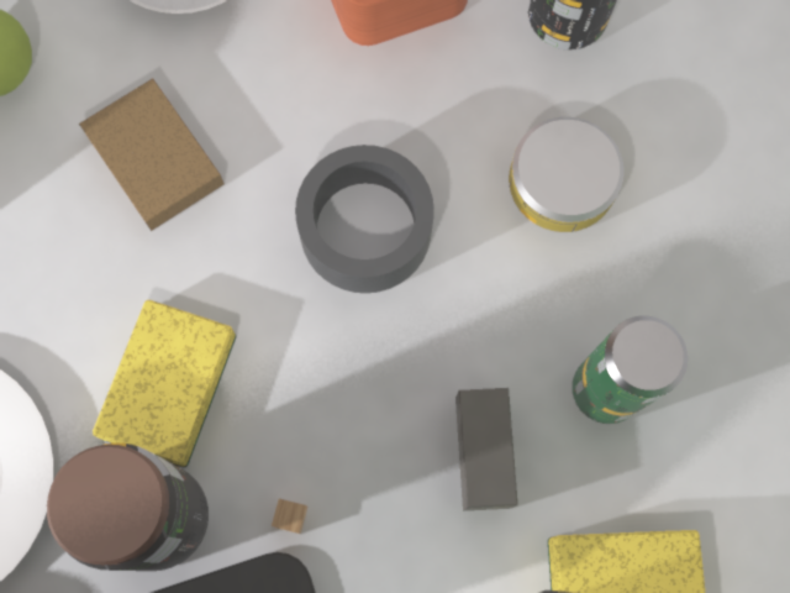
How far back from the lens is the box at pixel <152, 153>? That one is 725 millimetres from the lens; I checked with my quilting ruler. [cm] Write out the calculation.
Distance from the camera ≈ 72.5 cm, as given
So the depth is 72.5 cm.
